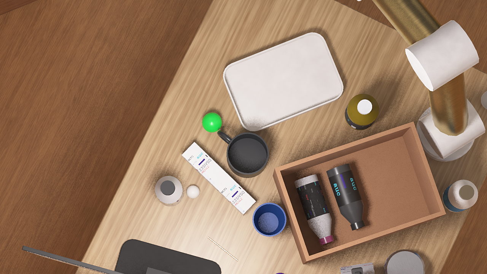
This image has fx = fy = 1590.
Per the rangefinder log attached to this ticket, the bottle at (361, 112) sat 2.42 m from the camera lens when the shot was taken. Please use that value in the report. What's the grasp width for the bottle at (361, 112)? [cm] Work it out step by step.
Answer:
Depth = 242.0 cm (from the question)
Edges: (348, 103), (374, 120)
Span in pixels = √((374 − 348)² + (120 − 103)²) = 31 px
Actual span = depth × span in pixels ÷ focal length = 242.0 × 31 ÷ 1590 = 4.7 cm
